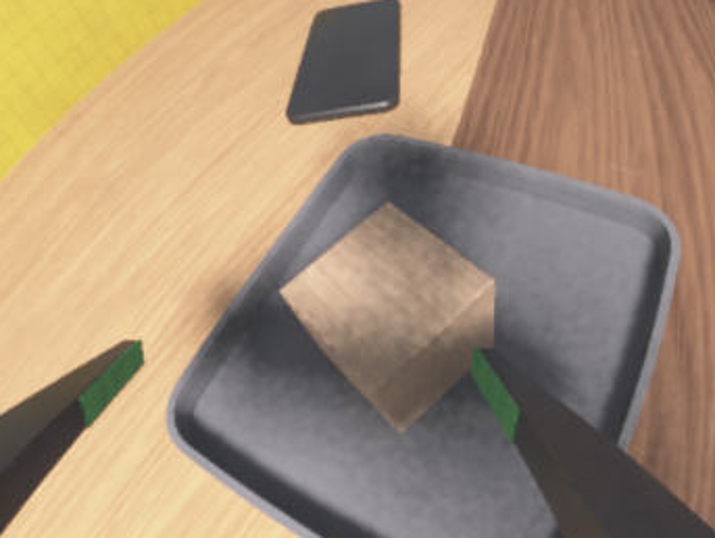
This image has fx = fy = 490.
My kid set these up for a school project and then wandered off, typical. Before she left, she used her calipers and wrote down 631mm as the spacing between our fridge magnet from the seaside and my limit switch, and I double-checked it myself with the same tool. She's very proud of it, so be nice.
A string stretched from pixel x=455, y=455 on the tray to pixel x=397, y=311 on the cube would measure 60mm.
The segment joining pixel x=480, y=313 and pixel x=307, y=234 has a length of 105mm.
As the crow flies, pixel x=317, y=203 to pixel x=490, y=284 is 110mm.
